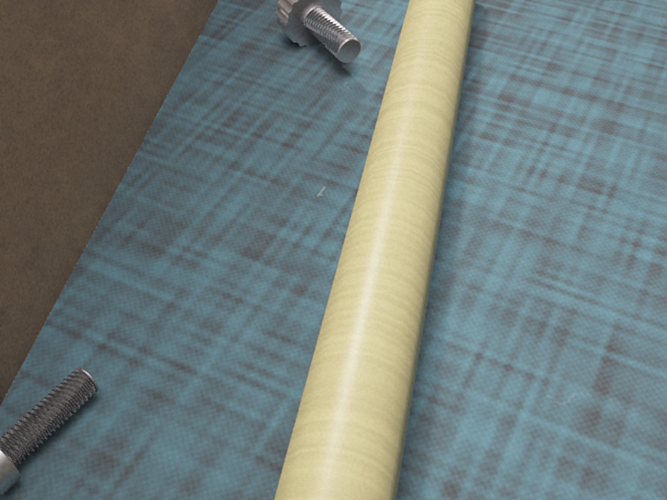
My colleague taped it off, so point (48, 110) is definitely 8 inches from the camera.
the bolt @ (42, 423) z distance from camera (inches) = 7
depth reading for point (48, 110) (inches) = 8
